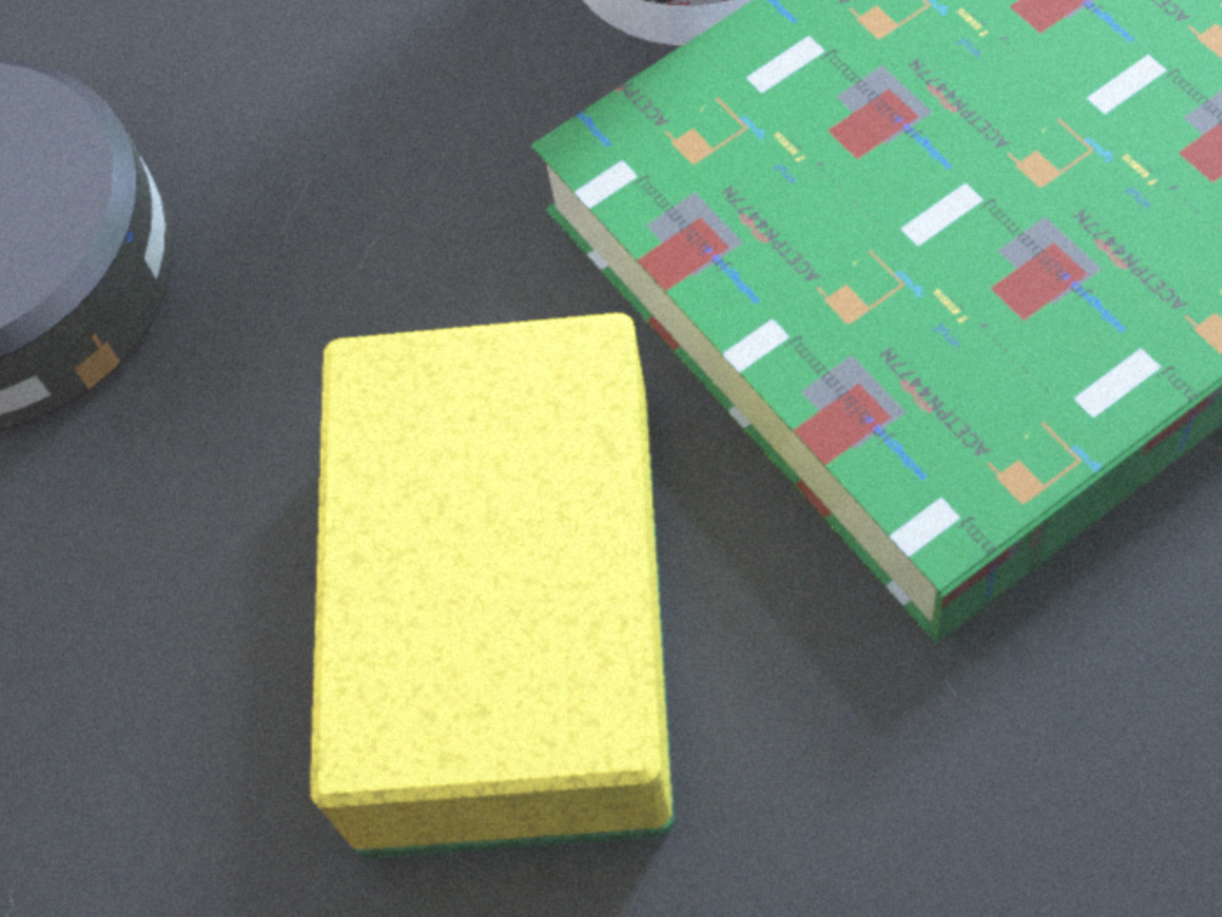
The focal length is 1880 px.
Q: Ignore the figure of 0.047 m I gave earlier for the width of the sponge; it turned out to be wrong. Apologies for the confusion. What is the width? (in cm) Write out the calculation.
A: Distance ≈ 35.8 cm
Edges: (317, 597), (658, 575)
Size in pixels = sqrt((658 - 317)^2 + (597 - 575)^2) = 342 px
Real size = distance * size in pixels / focal length = 35.8 * 342 / 1880 = 6.5 cm
